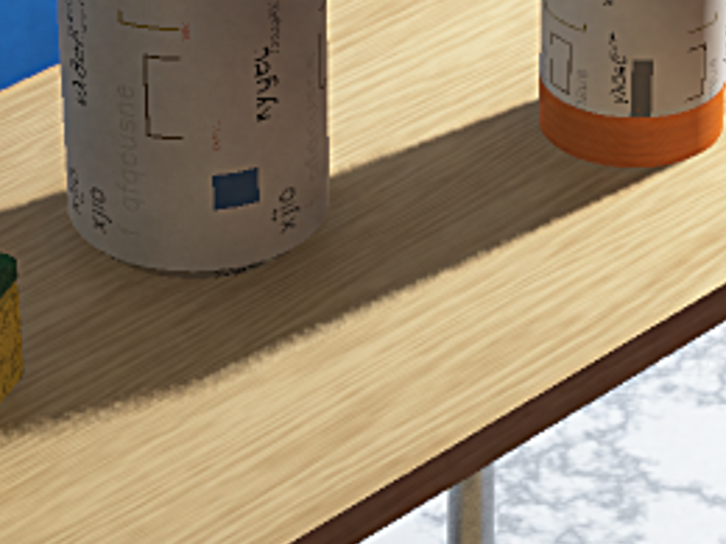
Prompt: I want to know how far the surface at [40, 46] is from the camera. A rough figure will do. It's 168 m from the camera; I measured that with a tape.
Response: Roughly 168 cm. The 168 m figure must have the wrong number or unit.

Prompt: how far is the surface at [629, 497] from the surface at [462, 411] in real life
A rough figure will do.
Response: 45 cm

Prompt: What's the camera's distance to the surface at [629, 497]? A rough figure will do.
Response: 134 cm

